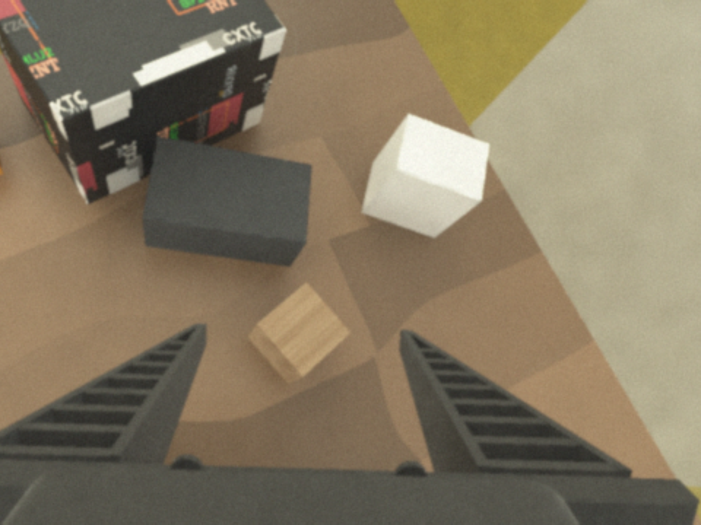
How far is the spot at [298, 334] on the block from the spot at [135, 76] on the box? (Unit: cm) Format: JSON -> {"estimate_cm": 12.8}
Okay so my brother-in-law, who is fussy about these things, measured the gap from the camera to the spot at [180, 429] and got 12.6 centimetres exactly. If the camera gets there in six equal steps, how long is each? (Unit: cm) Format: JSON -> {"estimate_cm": 2.1}
